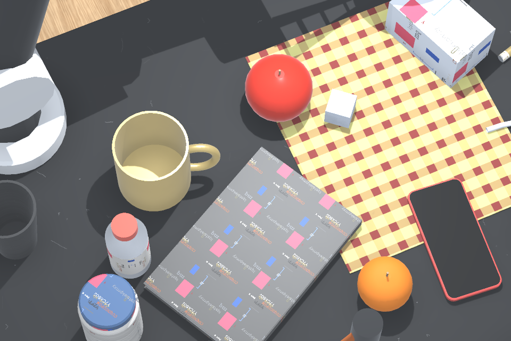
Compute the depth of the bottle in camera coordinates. Looks like 1.8m.
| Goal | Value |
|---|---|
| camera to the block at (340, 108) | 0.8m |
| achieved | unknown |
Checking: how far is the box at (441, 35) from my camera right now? Maybe 2m.
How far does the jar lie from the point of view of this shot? That's 1.8m.
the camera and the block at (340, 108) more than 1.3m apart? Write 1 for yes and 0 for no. 1
